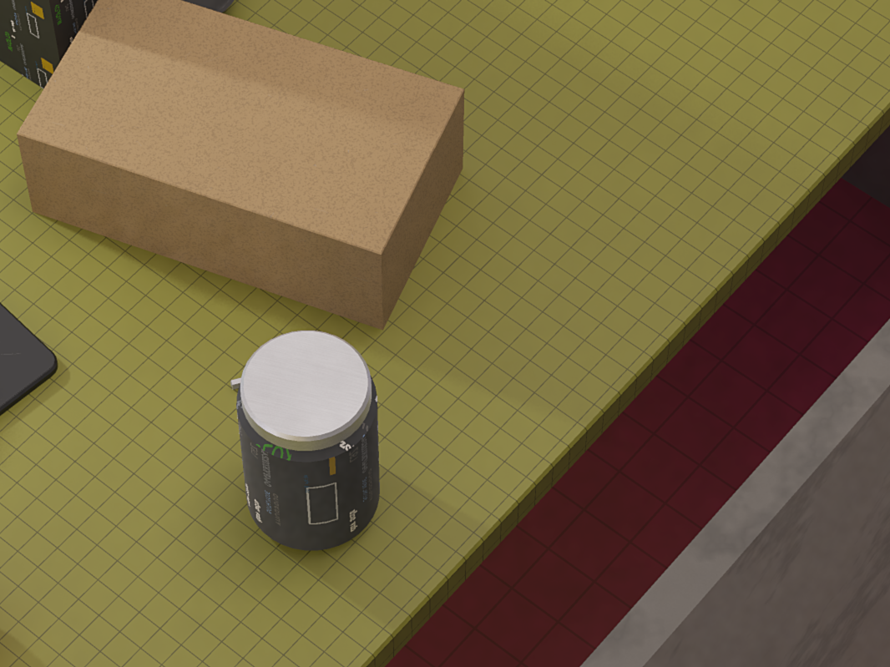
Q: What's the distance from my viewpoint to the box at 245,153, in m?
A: roughly 1.76 m
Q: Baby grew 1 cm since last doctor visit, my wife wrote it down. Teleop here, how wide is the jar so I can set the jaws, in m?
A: roughly 0.08 m
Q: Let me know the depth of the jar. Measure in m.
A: roughly 1.59 m
